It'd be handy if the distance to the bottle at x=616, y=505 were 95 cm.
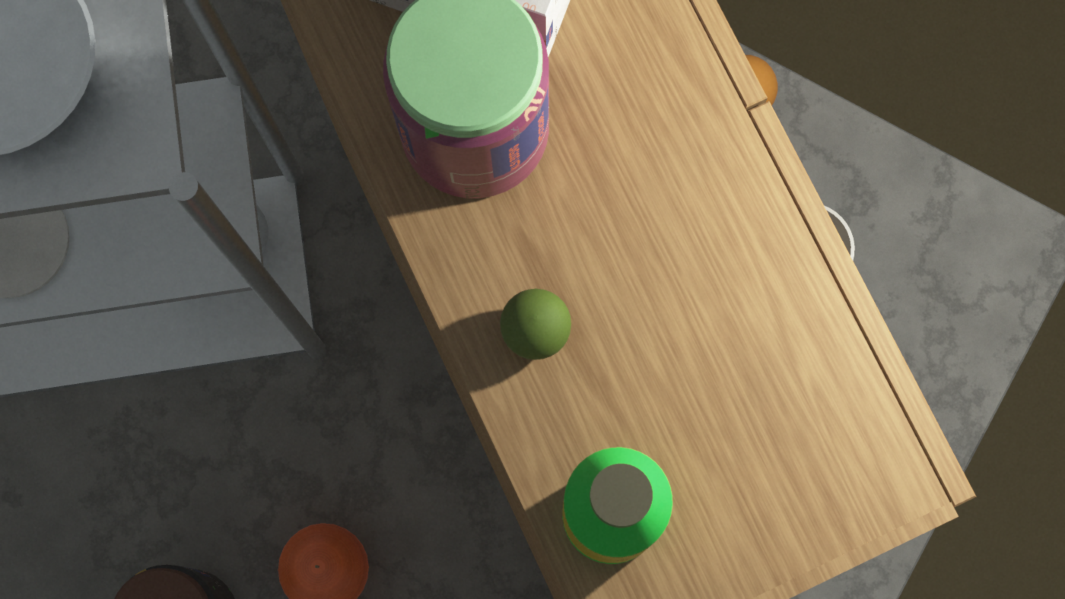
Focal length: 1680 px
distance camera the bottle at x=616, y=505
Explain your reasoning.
Physical span ≈ 5.4 cm
Edge pixels: (563, 505), (672, 505)
Span in pixels = 672 − 563 = 109 px
Depth = focal length × physical span / span in pixels = 1680 × 5.4 / 109 = 83.2 cm
